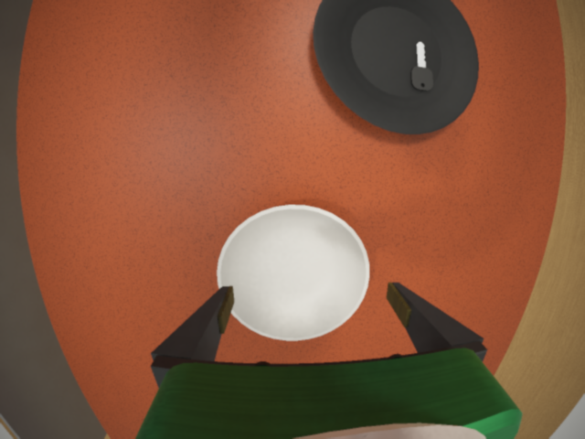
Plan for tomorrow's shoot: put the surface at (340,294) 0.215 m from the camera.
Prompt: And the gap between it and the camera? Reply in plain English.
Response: That's 0.263 m.

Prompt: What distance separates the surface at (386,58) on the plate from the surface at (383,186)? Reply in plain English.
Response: Around 0.117 m.

